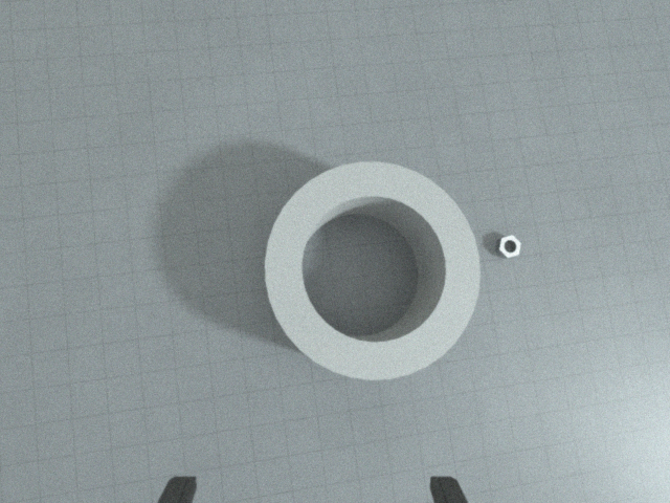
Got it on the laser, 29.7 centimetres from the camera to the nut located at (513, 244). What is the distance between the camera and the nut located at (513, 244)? 29.7 centimetres
